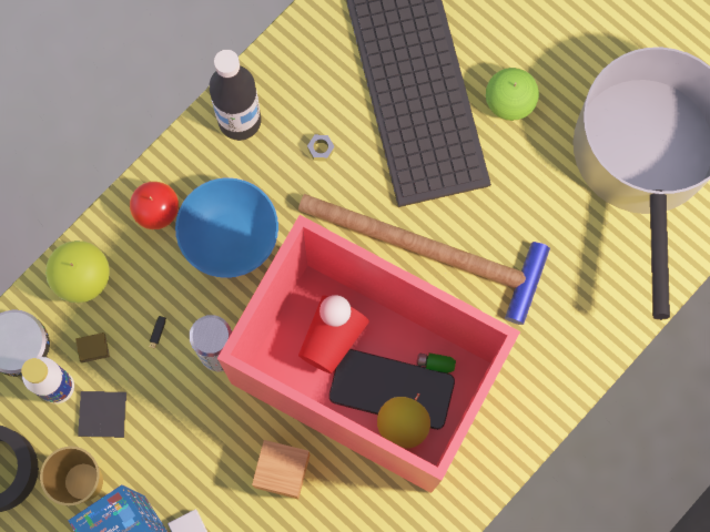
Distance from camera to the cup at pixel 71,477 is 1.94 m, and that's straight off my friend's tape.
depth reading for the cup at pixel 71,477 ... 1.94 m.
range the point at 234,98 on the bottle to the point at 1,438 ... 0.53 m.
